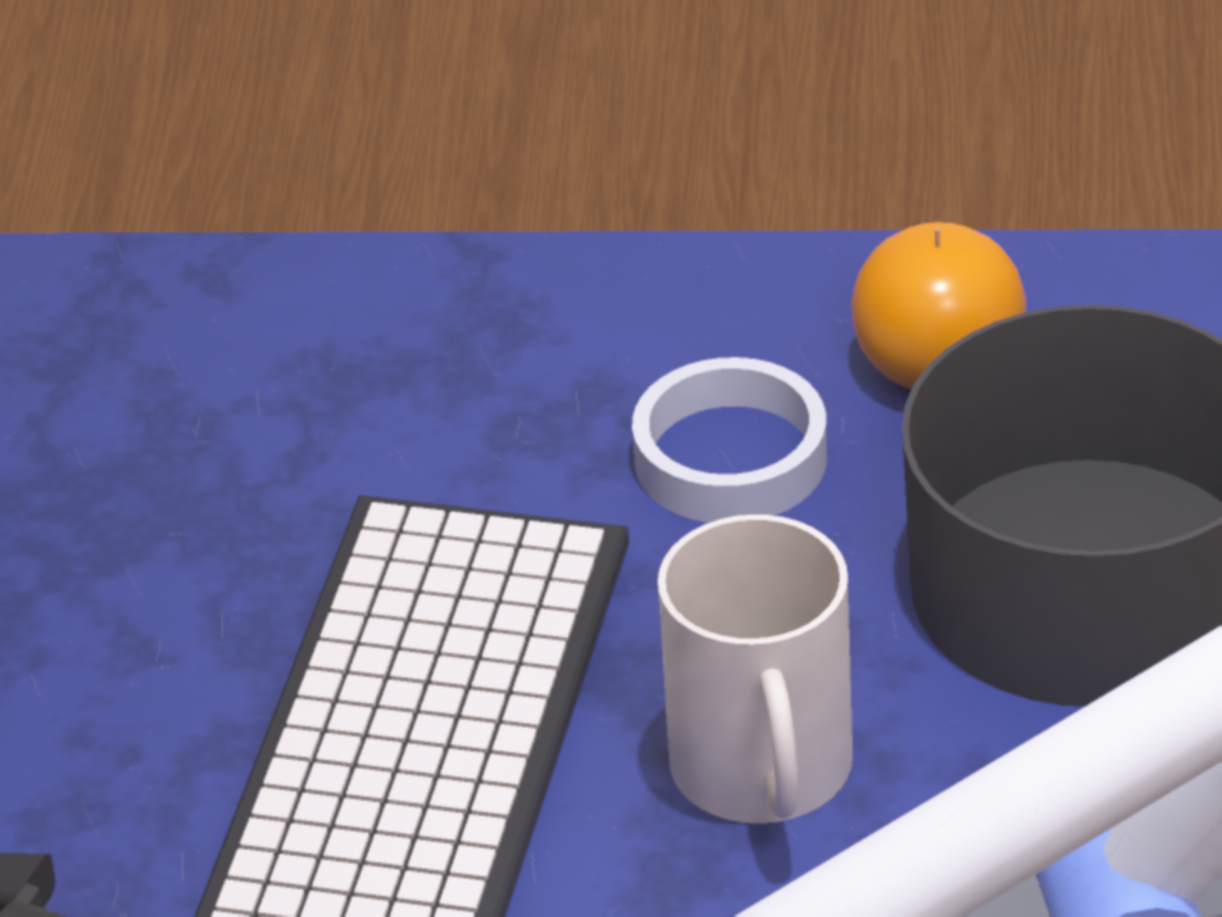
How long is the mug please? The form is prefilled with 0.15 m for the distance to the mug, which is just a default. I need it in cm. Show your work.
Depth ~ 232.7 cm
Edge pixels: (750, 515), (761, 822)
Span in the image = sqrt((761 - 750)**2 + (822 - 515)**2) = 307 px
Focal length ~ 5300 px
Actual span = depth * span in the image / focal length = 232.7 * 307 / 5300 = 13.5 cm
